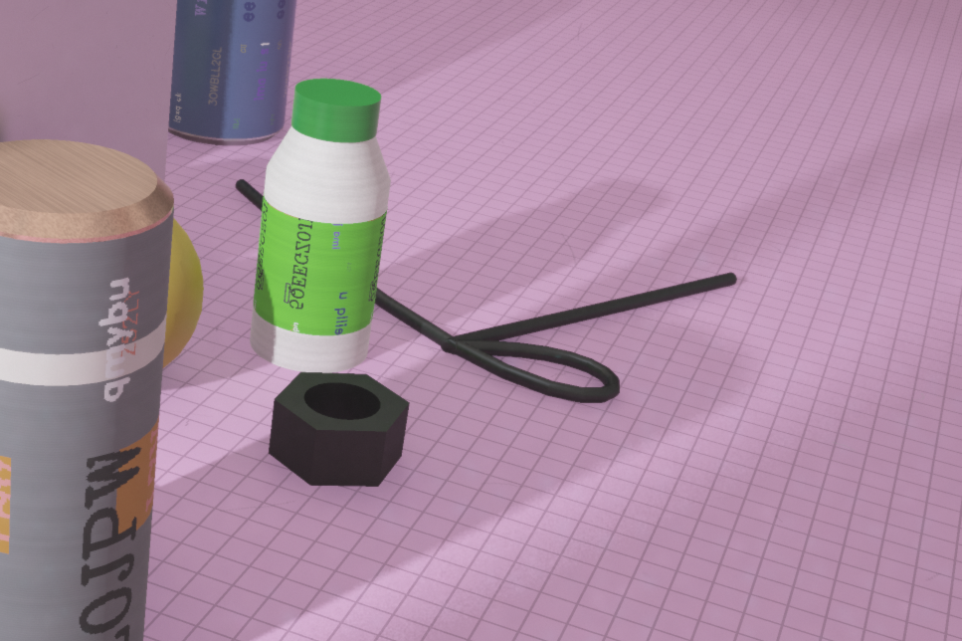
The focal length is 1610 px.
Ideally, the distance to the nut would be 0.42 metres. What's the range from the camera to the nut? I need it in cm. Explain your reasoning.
Actual span ≈ 4.3 cm
Opposite edges: (270, 427), (405, 431)
Span in the image = sqrt((405 - 270)^2 + (431 - 427)^2) = 135 px
Depth = focal length * actual span / span in the image = 1610 * 4.3 / 135 = 51.3 cm
